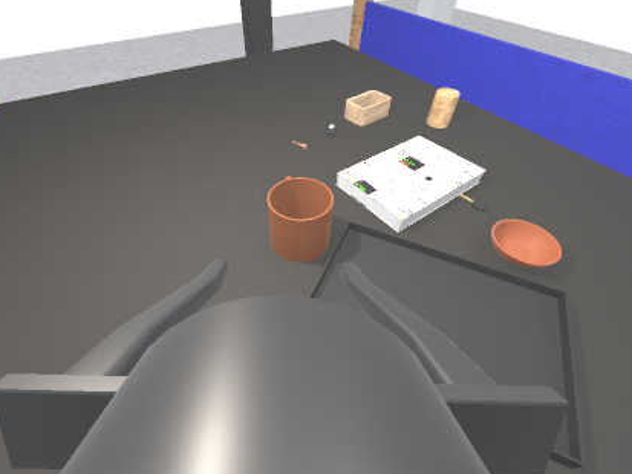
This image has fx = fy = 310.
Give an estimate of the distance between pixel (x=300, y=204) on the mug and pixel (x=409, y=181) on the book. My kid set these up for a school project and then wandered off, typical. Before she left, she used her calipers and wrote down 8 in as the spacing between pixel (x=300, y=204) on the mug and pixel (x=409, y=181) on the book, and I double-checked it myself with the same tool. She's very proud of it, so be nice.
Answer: 8 in
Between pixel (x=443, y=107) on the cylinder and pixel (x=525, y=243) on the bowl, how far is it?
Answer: 14.3 in
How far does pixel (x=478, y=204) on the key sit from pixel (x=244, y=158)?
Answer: 17.6 in
